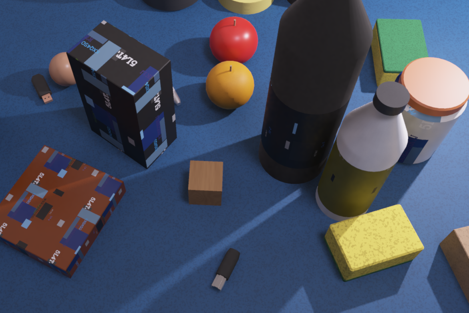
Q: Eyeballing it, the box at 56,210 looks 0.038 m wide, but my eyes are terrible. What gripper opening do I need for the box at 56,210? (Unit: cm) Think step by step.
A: Depth ~ 66.2 cm
Edge pixels: (16, 182), (97, 234)
Apparent span = sqrt((97 - 16)**2 + (234 - 182)**2) = 96 px
Focal length ~ 550 px
Real span = depth * apparent span / focal length = 66.2 * 96 / 550 = 11.6 cm
